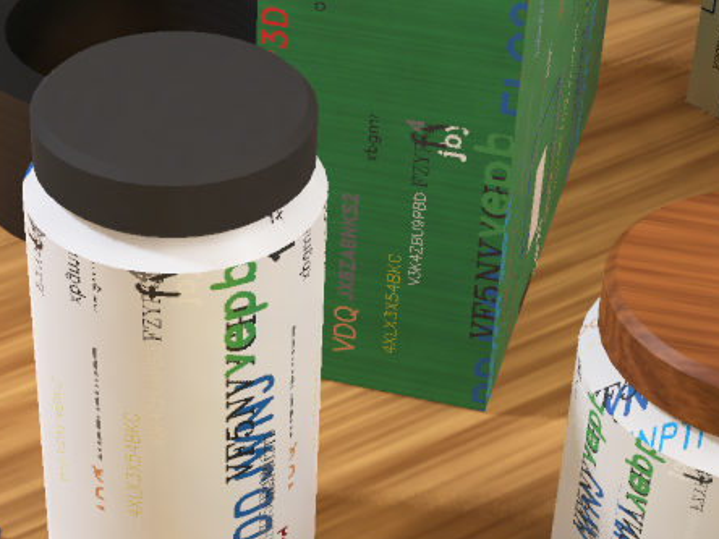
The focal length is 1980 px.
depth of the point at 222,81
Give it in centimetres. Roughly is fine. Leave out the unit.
39
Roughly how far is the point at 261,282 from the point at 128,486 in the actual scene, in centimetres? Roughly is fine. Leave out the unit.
6
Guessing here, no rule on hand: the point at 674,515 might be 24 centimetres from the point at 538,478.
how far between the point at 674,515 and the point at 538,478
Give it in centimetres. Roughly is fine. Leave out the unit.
10
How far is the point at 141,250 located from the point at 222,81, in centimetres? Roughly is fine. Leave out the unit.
4
